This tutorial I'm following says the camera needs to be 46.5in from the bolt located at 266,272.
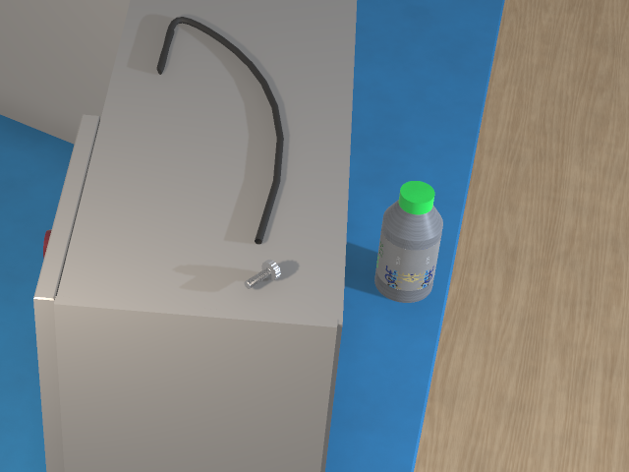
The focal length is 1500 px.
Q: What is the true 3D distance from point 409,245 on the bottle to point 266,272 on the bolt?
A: 11.9in
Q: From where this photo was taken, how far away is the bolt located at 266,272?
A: 40.2in
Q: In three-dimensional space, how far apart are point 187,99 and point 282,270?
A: 8in
